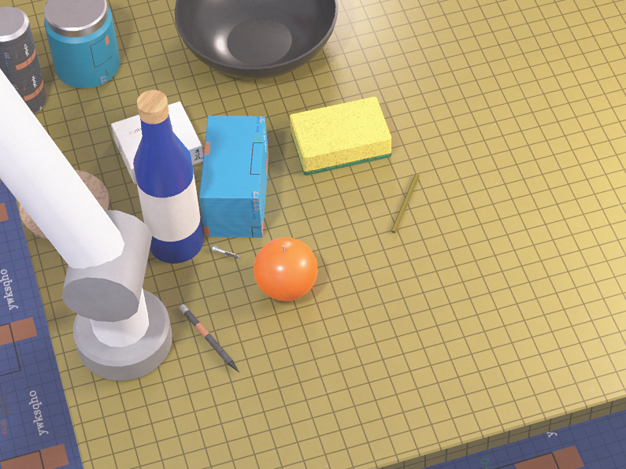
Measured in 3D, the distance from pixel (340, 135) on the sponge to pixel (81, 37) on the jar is 0.32m.
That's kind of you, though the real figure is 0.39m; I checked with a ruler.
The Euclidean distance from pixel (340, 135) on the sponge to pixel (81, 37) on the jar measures 0.39m.
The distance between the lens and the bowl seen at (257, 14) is 2.59m.
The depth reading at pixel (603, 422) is 3.31m.
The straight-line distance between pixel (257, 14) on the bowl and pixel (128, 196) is 0.38m.
